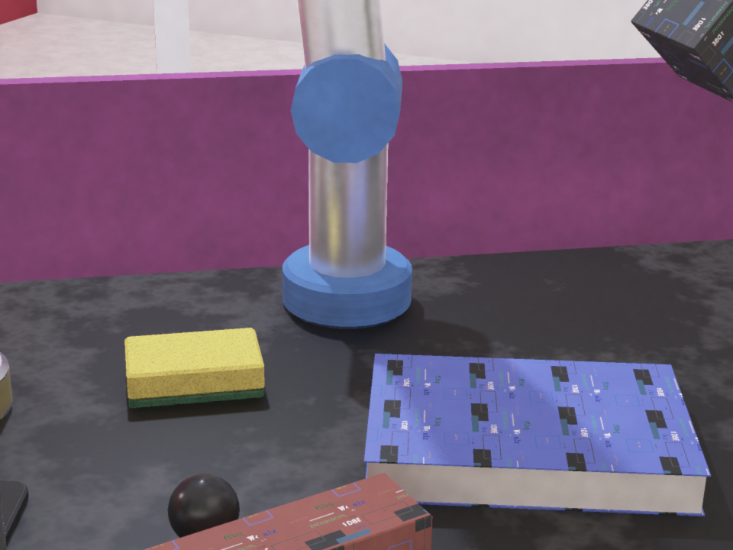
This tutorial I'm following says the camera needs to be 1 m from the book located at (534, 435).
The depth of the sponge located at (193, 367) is 0.841 m.
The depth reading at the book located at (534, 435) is 0.763 m.
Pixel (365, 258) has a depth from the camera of 0.955 m.
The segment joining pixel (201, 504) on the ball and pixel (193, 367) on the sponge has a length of 0.173 m.
